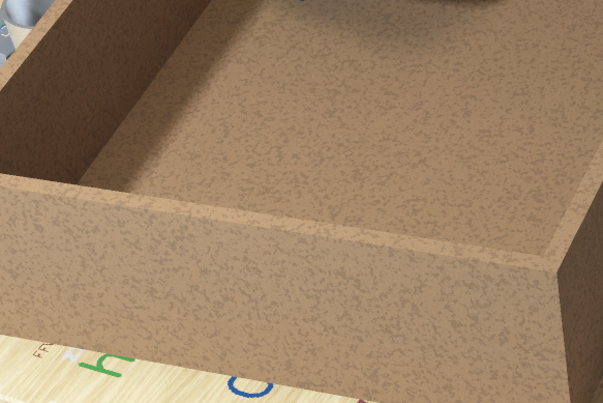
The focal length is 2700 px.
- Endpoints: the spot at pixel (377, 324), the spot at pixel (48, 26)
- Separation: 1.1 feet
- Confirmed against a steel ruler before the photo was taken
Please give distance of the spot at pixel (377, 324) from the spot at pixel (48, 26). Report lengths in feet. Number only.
1.1
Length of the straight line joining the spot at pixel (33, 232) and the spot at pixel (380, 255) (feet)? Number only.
0.8
